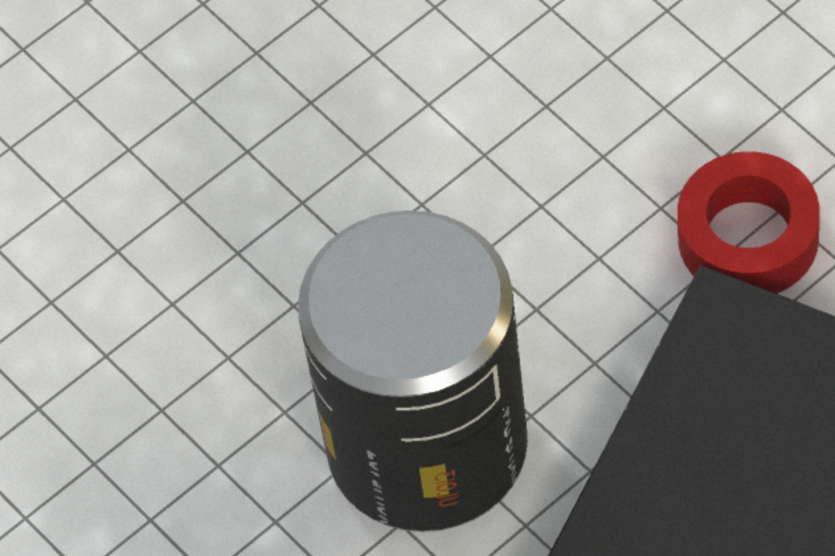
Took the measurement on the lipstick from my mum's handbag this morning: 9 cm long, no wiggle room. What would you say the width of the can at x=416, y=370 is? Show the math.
Depth ≈ 130.5 cm
Opposite edges: (311, 382), (519, 360)
Span in the image = √((519 − 311)² + (382 − 360)²) = 209 px
Focal length ≈ 3770 px
Real span = depth × span in the image / focal length = 130.5 × 209 / 3770 = 7.2 cm
